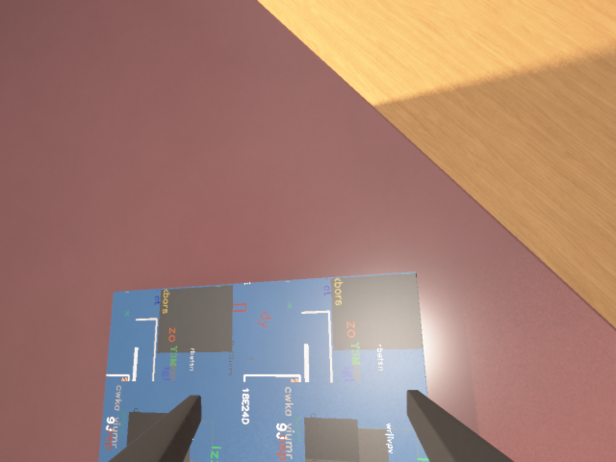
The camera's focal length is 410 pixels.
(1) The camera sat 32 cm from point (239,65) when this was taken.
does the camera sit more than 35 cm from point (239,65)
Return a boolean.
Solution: False
